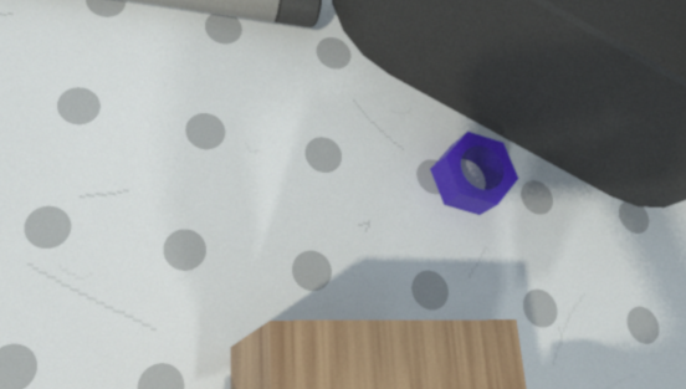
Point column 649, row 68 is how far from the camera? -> Roughly 15.3 cm
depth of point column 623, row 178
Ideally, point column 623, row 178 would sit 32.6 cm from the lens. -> Roughly 19.1 cm
